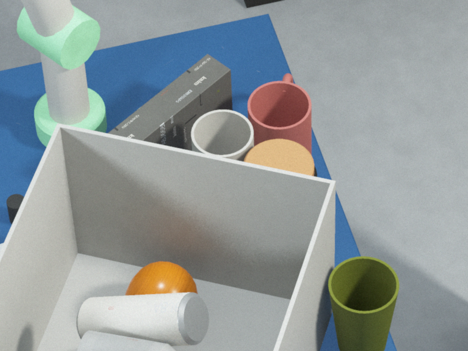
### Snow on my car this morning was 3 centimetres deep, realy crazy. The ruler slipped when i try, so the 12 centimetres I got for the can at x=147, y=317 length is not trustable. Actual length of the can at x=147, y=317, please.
14 centimetres.

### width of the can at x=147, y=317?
5 centimetres, roughly.

